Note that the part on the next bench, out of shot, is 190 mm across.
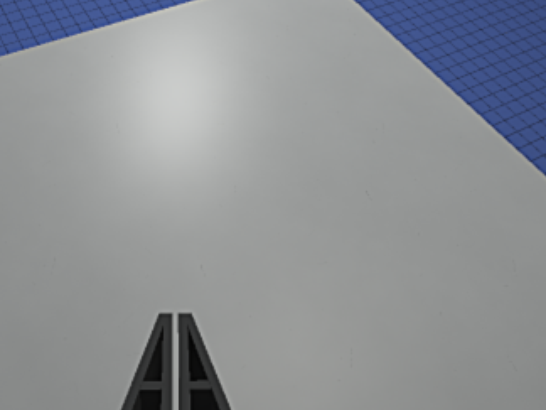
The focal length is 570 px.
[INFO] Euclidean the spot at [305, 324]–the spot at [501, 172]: 241 mm
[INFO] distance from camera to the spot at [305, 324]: 424 mm
